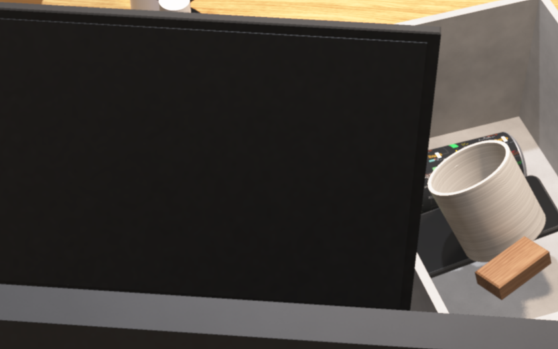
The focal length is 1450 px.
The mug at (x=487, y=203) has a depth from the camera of 1271 mm.
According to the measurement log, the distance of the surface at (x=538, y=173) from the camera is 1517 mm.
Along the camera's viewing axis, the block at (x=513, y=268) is 1256 mm out.
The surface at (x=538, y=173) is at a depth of 1517 mm.
